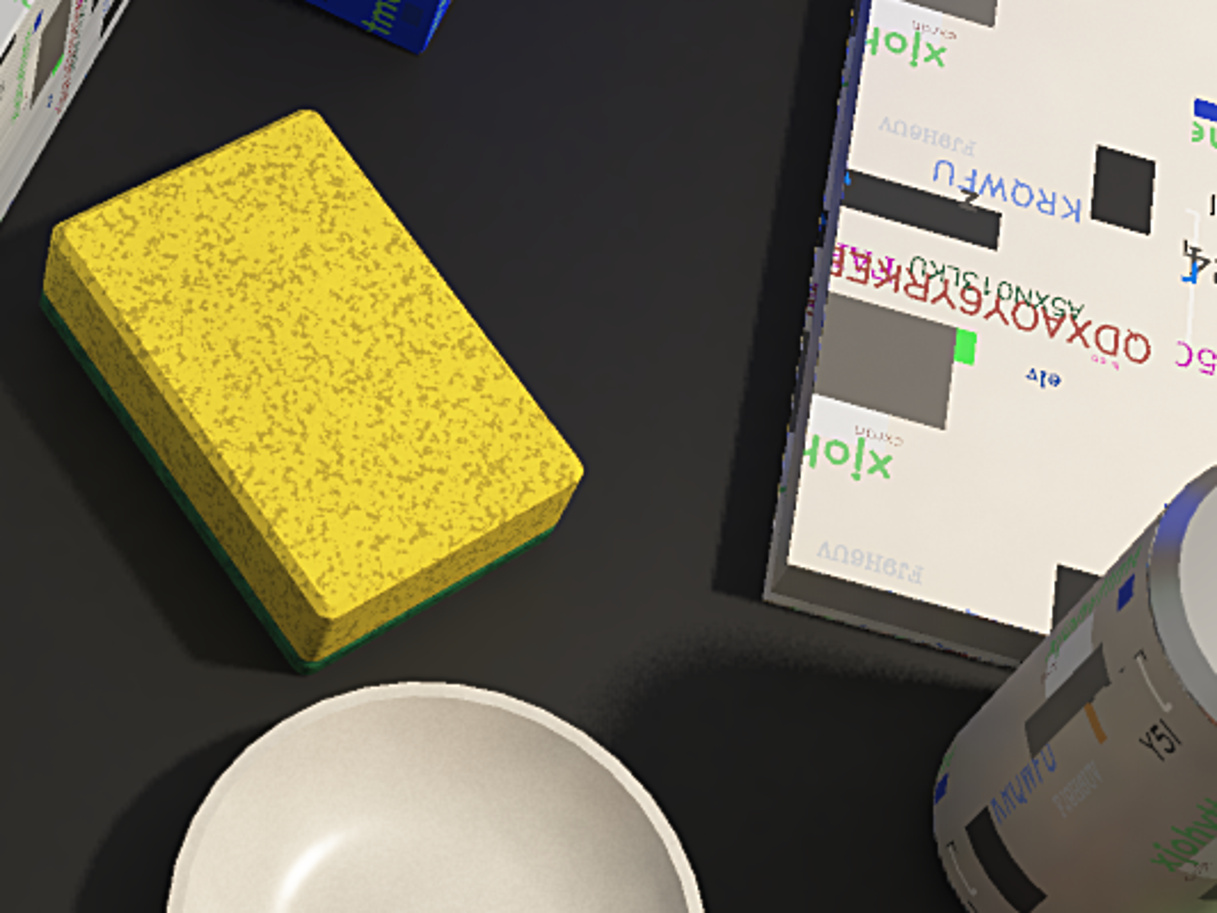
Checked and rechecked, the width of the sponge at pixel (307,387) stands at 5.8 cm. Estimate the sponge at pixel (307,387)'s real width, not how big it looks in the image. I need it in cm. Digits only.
5.8
